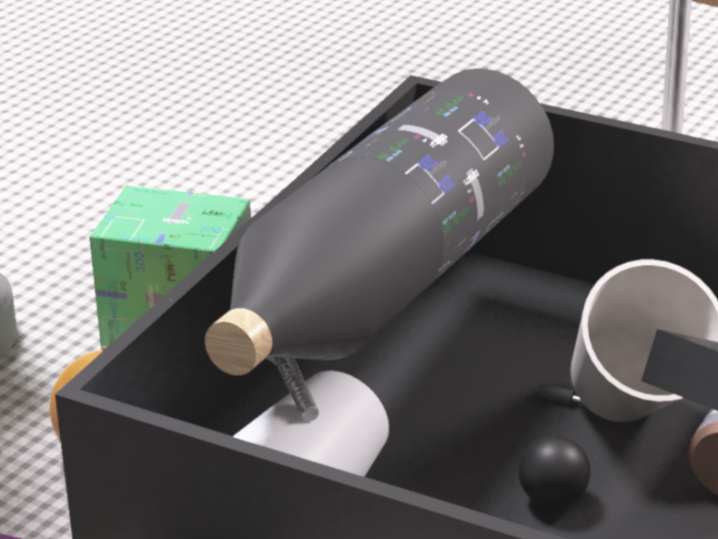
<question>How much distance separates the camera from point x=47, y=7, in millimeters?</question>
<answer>1752mm</answer>
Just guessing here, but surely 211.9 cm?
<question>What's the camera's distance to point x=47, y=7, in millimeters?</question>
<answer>1752mm</answer>
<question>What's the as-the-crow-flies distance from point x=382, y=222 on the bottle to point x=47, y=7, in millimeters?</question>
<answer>714mm</answer>
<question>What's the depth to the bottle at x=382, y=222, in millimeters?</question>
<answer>1120mm</answer>
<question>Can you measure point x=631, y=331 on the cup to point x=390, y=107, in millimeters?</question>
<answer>214mm</answer>
